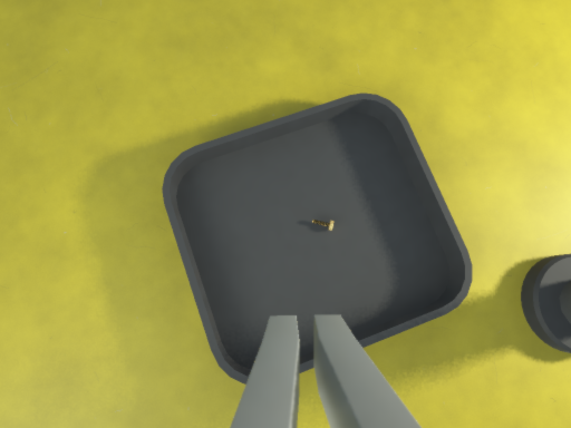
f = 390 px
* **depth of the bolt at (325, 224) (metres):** 0.37
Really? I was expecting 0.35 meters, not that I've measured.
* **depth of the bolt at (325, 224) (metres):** 0.37
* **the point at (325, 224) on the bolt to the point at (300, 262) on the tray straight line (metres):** 0.04
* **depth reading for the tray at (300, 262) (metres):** 0.37
